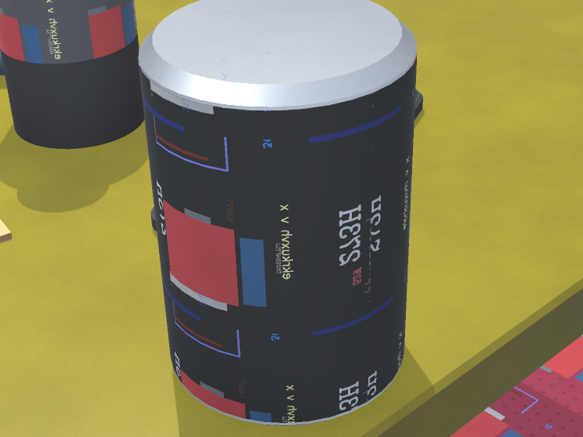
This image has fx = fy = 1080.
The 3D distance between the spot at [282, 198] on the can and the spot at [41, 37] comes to 209mm.
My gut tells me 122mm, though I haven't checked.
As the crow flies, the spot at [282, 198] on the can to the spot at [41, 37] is 209mm.
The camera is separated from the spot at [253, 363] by 300mm.
